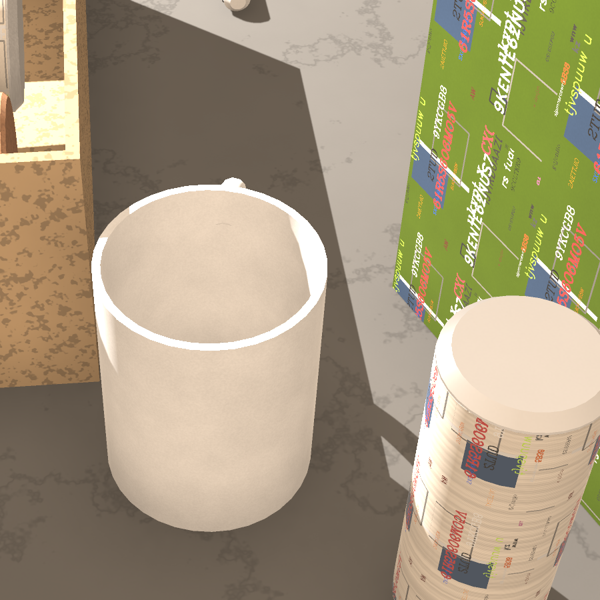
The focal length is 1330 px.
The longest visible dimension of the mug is 12.9 centimetres.
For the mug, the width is 7.7 centimetres.
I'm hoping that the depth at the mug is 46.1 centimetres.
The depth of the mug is 44.6 centimetres.
